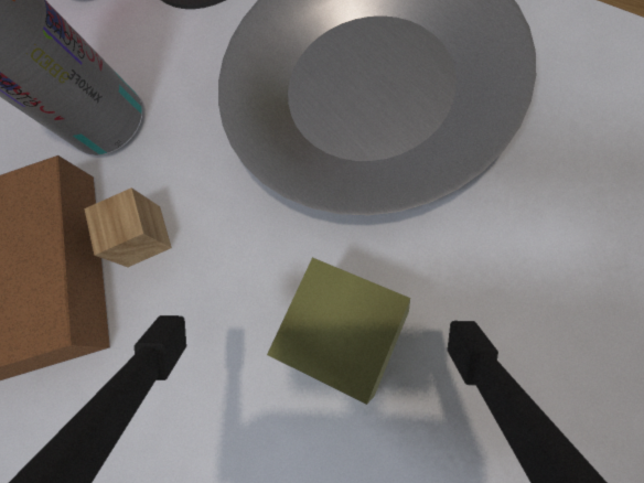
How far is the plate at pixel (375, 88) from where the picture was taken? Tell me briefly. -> 25.5 centimeters from the camera.
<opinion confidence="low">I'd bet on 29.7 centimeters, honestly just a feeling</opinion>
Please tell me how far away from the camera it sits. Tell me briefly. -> Approximately 25.5 centimeters.
